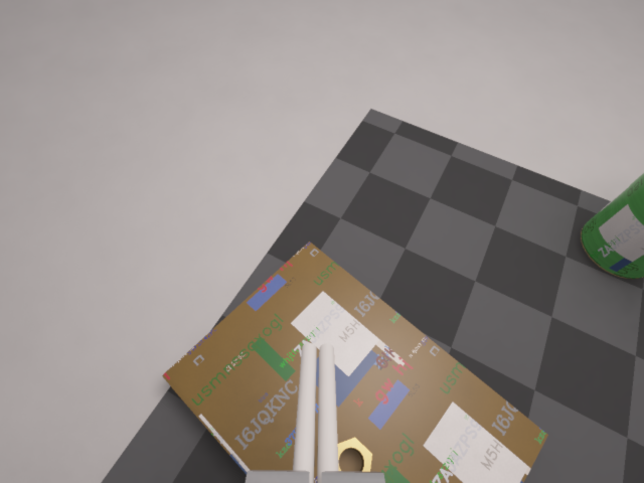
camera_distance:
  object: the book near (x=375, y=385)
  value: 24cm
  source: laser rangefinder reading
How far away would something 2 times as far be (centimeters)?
48cm
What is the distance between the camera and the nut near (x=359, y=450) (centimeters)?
21.1cm
